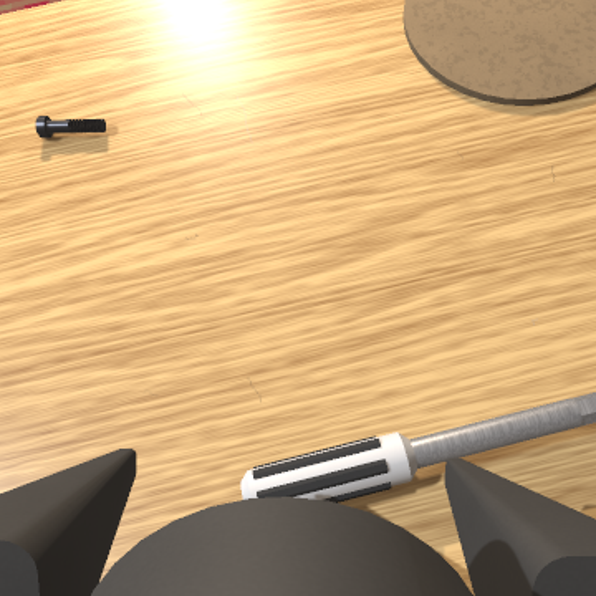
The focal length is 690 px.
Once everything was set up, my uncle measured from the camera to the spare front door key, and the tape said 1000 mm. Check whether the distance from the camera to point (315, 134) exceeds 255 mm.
yes

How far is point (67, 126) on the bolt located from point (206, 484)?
171 mm

